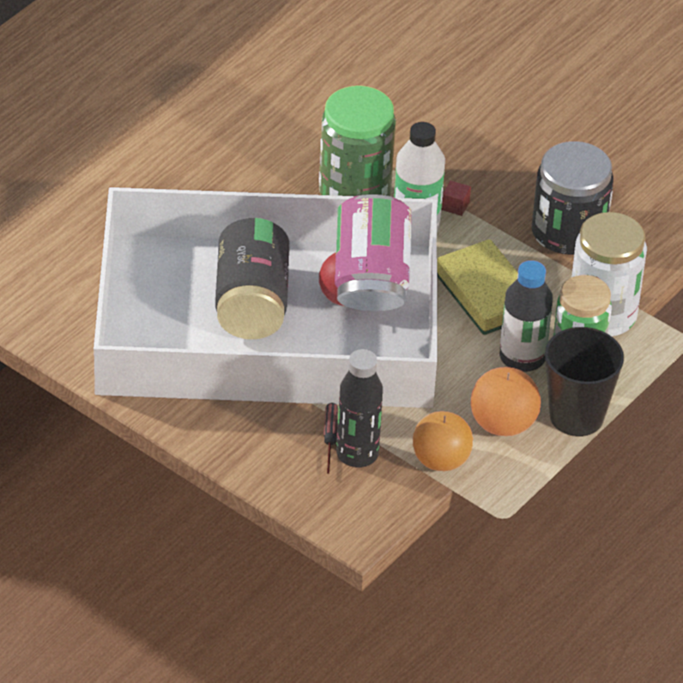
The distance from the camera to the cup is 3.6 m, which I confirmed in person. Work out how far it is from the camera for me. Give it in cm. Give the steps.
Distance = 360.0 cm (your figure)
There's nothing to calculate: the depth is 360.0 cm.
